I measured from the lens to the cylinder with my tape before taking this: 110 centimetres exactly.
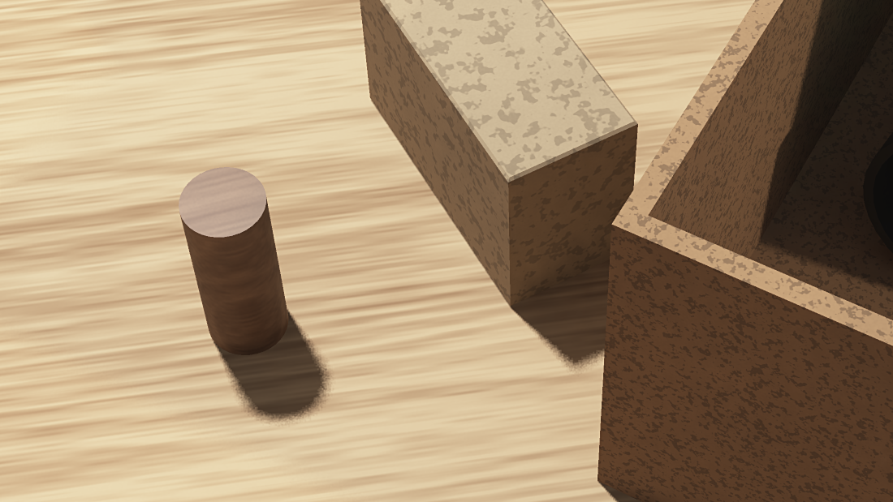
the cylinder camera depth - 110 centimetres
